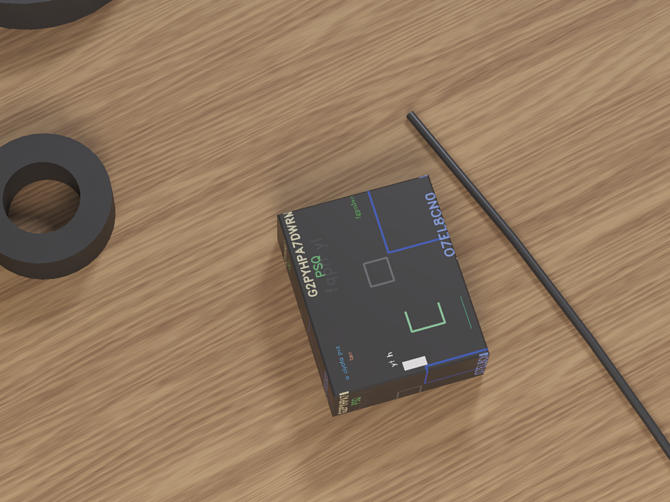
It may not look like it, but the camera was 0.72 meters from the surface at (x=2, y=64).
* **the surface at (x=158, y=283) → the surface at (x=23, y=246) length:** 0.047 meters
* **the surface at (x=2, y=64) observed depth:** 0.72 meters
